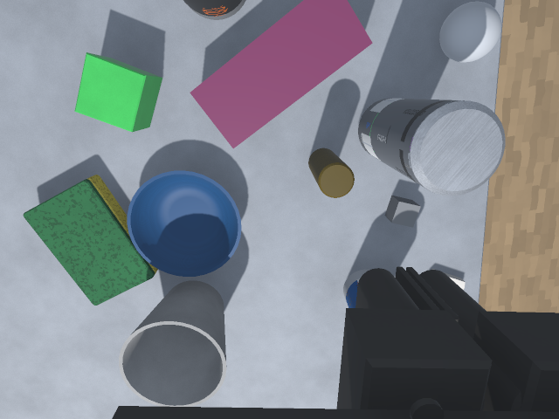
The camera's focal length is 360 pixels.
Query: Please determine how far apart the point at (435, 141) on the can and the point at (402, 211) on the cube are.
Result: 5.5 in
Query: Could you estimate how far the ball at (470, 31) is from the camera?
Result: 10.3 in
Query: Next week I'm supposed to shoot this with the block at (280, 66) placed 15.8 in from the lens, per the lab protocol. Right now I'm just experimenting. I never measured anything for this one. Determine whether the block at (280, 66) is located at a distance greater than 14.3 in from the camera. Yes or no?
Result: no
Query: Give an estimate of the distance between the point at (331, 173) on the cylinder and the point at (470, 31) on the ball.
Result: 5.8 in
